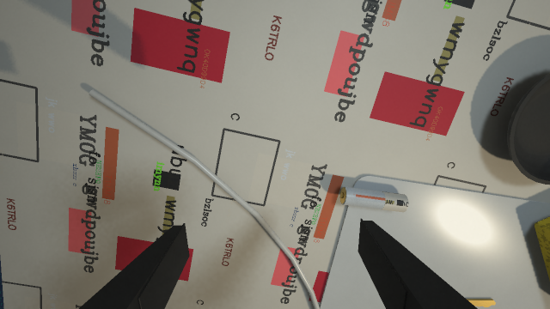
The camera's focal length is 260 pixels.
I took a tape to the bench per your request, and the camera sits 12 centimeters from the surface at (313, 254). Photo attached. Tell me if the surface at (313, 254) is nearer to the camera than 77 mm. no
